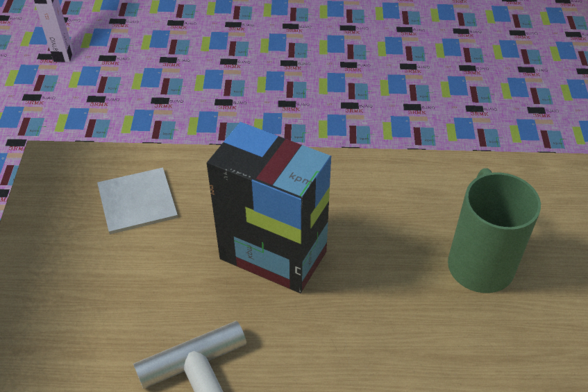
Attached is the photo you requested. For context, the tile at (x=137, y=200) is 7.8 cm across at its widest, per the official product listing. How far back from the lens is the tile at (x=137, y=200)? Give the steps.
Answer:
True span = 7.8 cm (as stated)
Endpoints: (103, 208), (169, 192)
Apparent span = √((169 − 103)² + (208 − 192)²) = 68 px
Focal length ≈ 750 px
Distance from the camera = focal length × true span ÷ apparent span = 750 × 7.8 ÷ 68 = 86.0 cm
